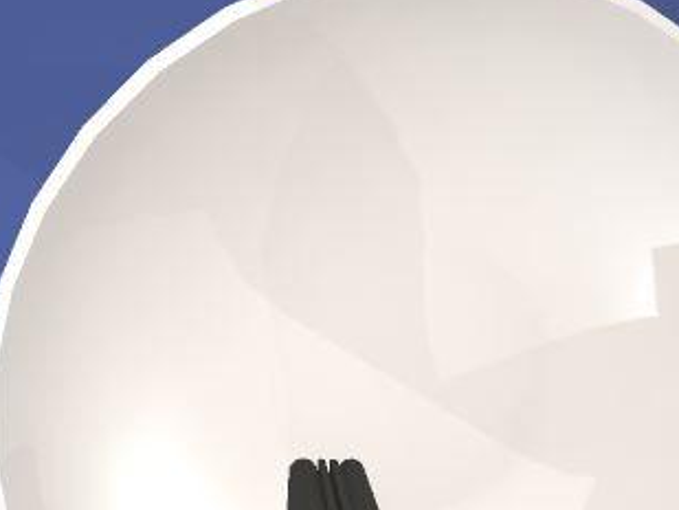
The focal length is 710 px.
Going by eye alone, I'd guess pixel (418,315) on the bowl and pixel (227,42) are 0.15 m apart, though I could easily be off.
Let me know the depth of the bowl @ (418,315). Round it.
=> Roughly 0.19 m.
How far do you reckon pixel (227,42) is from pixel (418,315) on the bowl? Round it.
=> Roughly 0.09 m.
